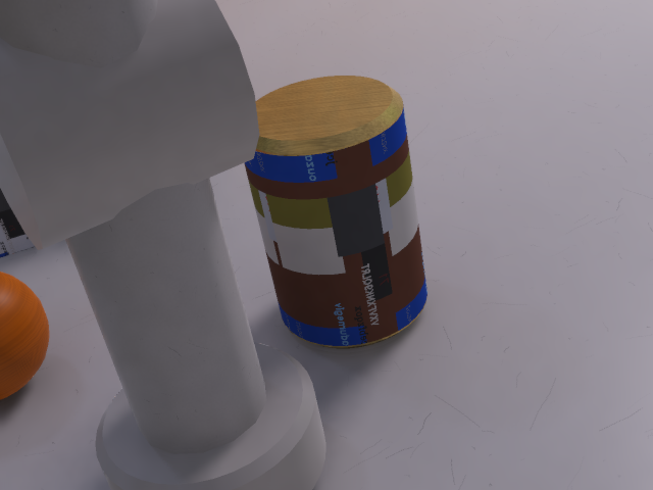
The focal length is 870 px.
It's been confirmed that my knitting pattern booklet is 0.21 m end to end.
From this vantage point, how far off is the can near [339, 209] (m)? Approximately 0.365 m.
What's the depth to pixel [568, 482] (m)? Approximately 0.324 m.
